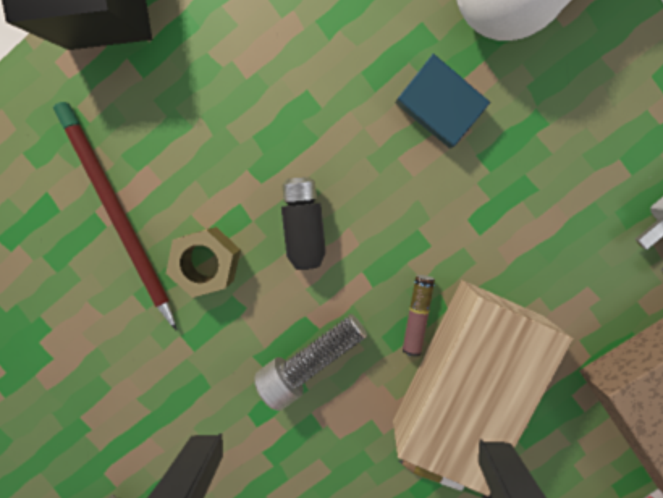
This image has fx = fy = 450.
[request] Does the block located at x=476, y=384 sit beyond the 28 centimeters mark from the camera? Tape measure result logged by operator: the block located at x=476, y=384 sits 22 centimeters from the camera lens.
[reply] no
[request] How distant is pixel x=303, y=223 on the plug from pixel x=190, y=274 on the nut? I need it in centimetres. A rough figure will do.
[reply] 7
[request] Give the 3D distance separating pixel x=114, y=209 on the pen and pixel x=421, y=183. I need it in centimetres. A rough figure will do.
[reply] 17
